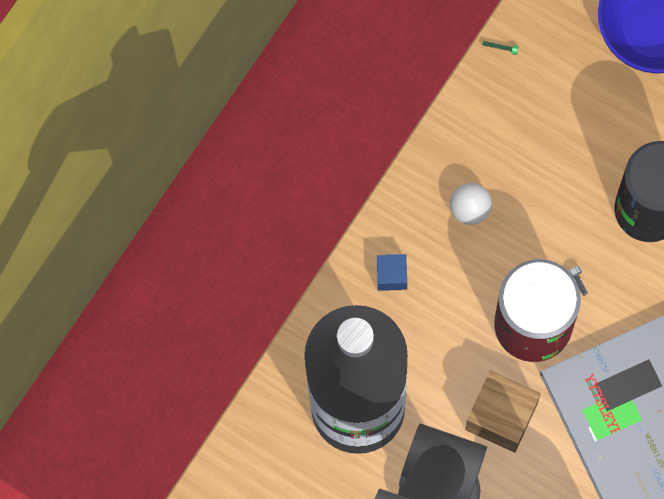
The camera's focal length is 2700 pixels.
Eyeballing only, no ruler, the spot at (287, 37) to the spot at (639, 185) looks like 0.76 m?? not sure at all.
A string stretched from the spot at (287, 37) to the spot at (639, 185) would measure 0.95 m.
